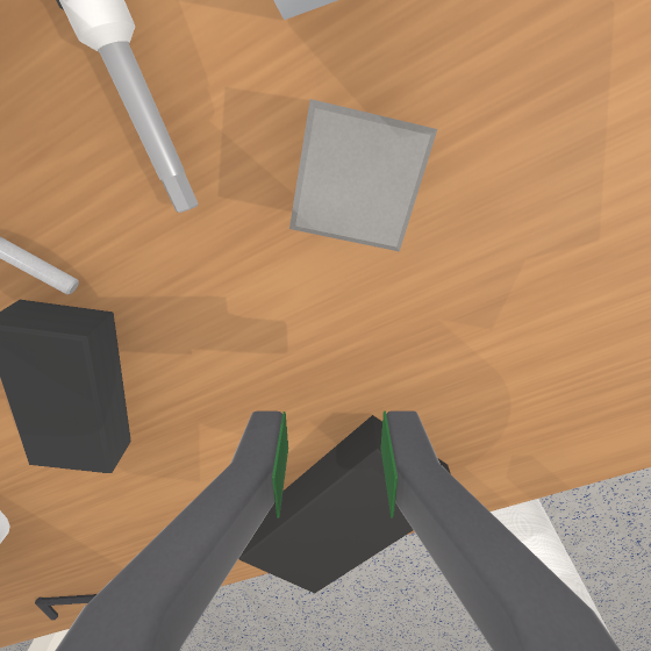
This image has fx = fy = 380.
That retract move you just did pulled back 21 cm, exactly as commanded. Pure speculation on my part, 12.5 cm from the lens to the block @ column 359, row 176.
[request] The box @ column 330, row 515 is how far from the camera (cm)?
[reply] around 17 cm
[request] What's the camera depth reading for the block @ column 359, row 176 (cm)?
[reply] around 9.2 cm
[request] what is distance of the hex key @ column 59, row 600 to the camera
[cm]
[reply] around 24.4 cm
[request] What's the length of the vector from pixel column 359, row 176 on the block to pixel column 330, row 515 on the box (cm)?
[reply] around 14.3 cm
